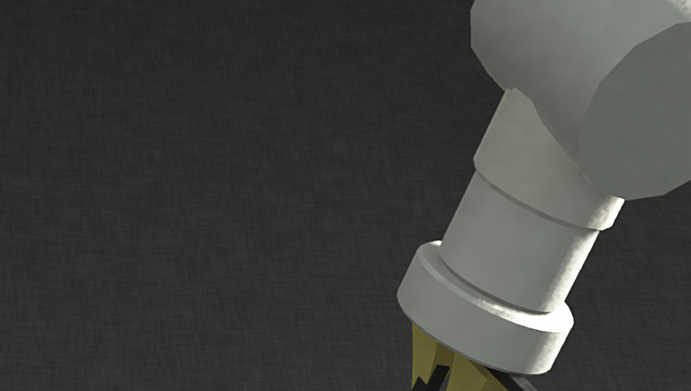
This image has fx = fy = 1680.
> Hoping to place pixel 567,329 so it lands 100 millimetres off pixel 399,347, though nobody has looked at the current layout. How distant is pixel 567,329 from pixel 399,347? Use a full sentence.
In the real scene, pixel 399,347 and pixel 567,329 are separated by 2094 millimetres, point to point.
